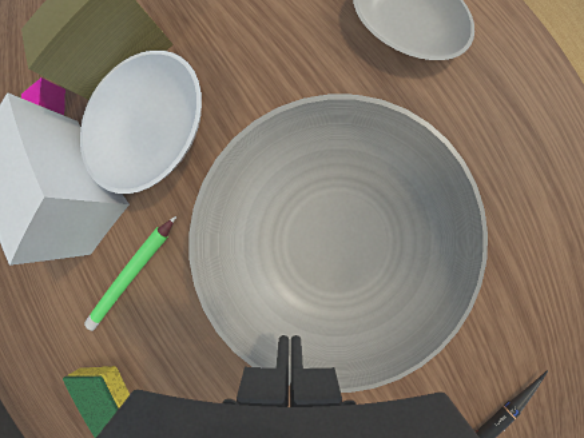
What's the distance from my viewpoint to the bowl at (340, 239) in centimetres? Around 18 centimeters.
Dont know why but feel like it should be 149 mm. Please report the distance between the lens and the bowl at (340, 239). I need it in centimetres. Around 18 centimeters.
